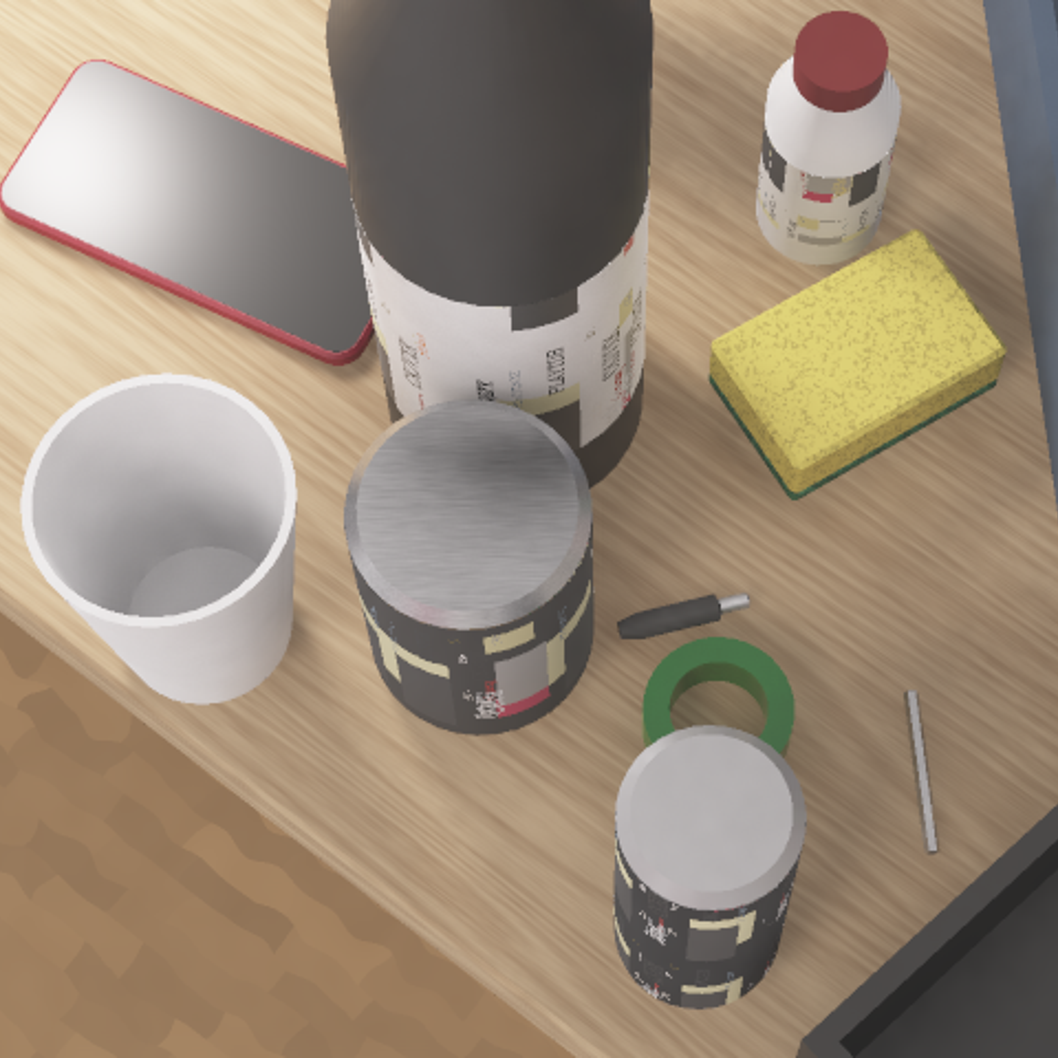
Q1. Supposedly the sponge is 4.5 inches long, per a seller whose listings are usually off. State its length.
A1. I'd say 3.5 inches.

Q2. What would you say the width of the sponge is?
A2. Maybe 2.3 inches.

